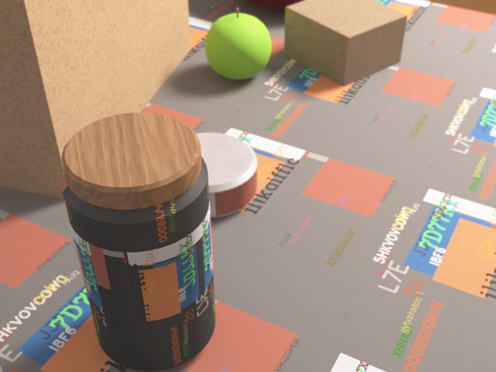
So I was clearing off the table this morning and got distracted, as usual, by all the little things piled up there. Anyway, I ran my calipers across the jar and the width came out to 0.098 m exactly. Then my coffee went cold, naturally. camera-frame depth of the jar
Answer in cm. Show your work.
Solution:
True span ~ 9.8 cm (as stated)
Edge pixels: (78, 257), (210, 225)
Apparent span = sqrt((210 - 78)**2 + (257 - 225)**2) = 136 px
Focal length ~ 650 px
Depth = focal length * true span / apparent span = 650 * 9.8 / 136 = 46.8 cm
